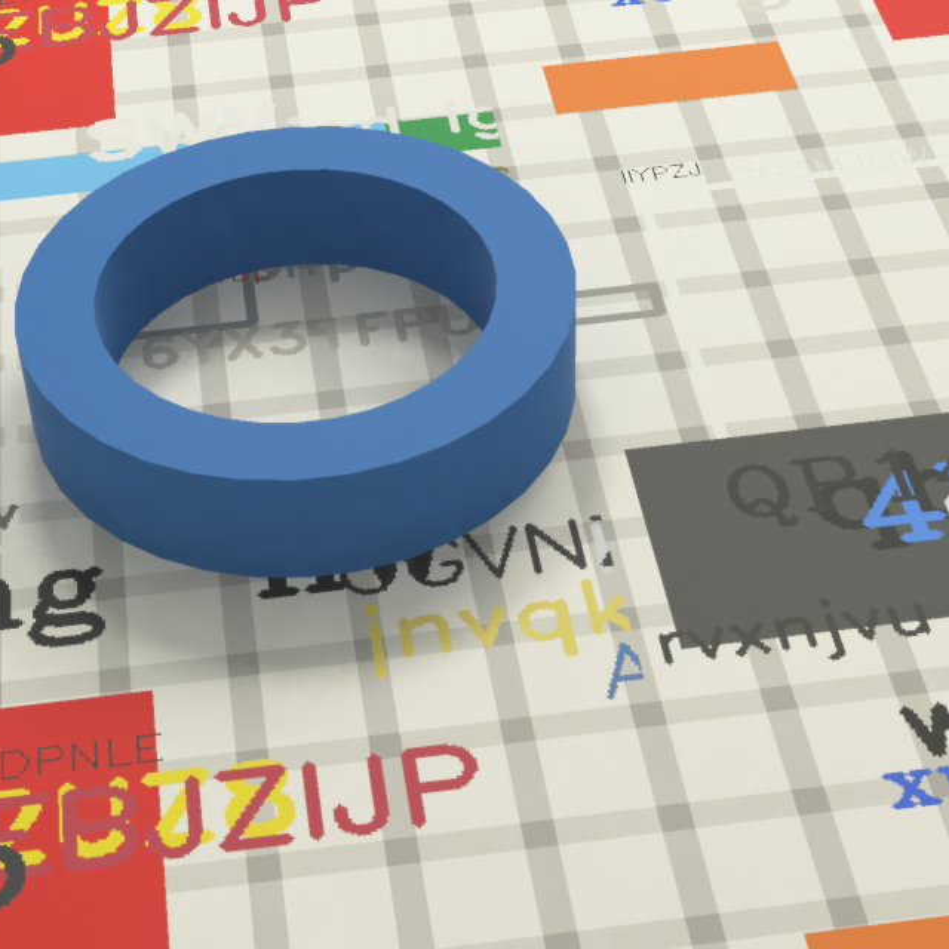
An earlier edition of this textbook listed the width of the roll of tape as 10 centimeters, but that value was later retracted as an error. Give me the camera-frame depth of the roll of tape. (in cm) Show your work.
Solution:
True span ≈ 10.2 cm
Edges: (18, 352), (574, 352)
Span in the image = 574 − 18 = 556 px
Focal length ≈ 2410 px
Depth = focal length × true span ÷ span in the image = 2410 × 10.2 ÷ 556 = 44.2 cm
